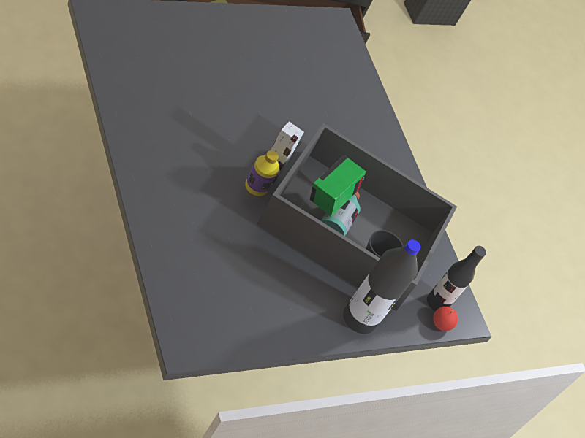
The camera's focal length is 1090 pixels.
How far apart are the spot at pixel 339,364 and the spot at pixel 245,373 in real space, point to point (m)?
0.32 meters
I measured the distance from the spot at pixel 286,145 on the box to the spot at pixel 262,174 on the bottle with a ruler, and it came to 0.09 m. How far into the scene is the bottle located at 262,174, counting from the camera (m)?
2.67 meters
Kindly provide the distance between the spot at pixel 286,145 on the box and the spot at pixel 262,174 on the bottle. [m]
0.09 meters
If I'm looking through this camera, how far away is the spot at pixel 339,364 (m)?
3.41 meters
